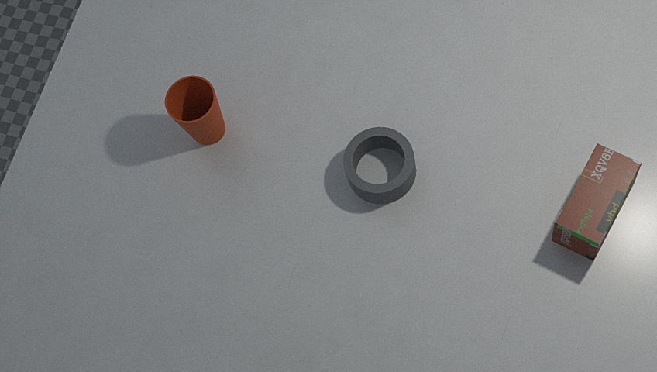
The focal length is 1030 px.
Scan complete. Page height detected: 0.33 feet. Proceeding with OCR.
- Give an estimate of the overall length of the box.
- Approximately 0.5 feet
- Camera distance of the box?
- Approximately 4.6 feet
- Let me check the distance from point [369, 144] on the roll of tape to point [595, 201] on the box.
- Approximately 1.1 feet
